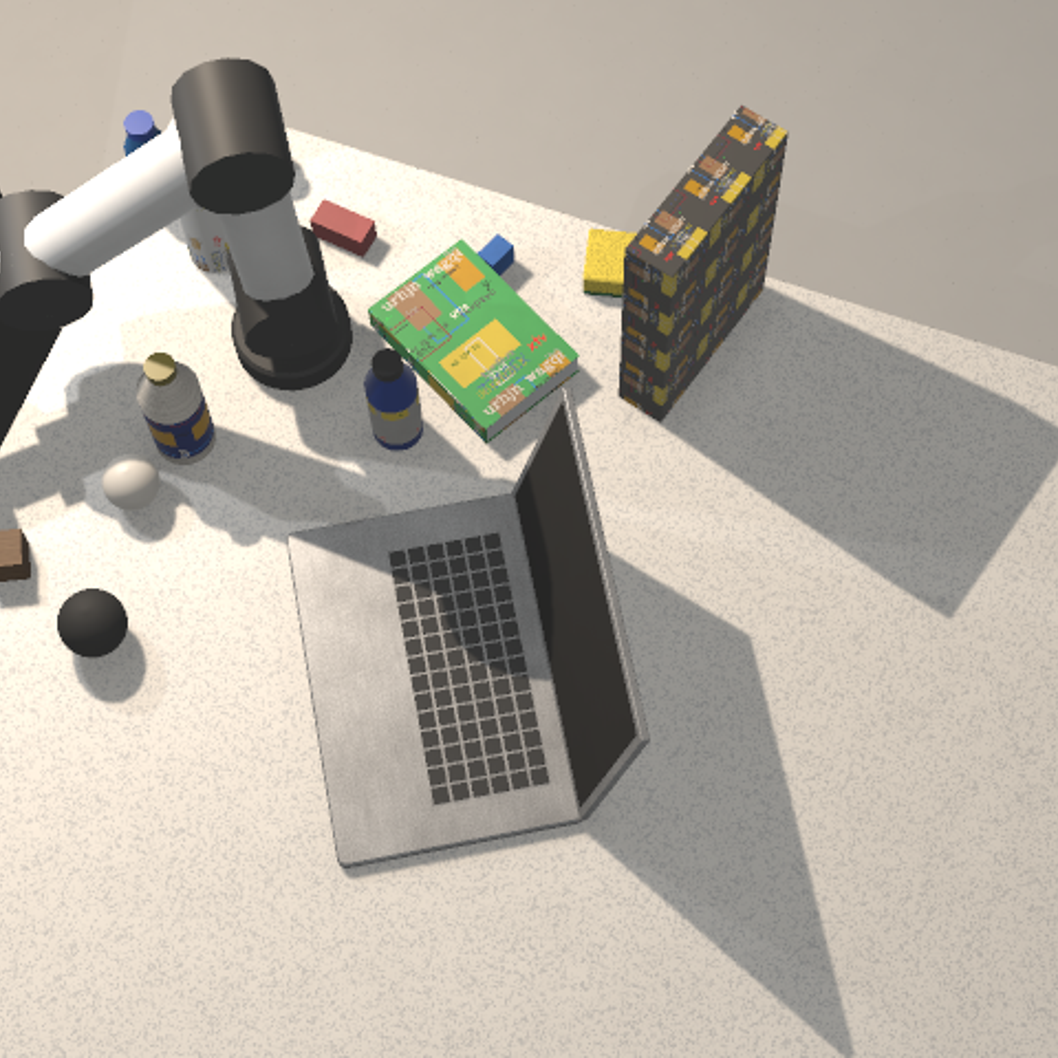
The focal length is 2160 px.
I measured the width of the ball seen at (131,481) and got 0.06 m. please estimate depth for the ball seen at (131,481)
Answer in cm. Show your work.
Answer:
Real span ≈ 6.0 cm (given)
Opposite edges: (111, 461), (151, 502)
Span in the image = √((151 − 111)² + (502 − 461)²) = 57 px
Distance = focal length × real span / span in the image = 2160 × 6.0 / 57 = 227.4 cm
